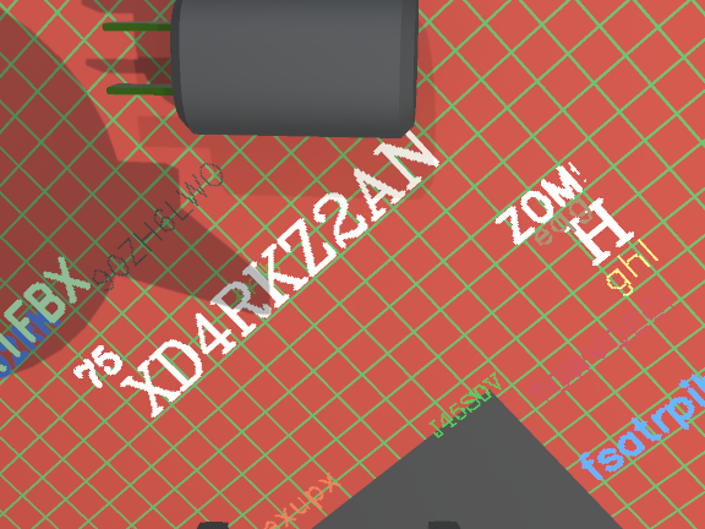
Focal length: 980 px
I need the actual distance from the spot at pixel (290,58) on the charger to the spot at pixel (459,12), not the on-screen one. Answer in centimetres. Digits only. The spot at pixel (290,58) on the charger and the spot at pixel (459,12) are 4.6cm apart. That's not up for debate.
4.6
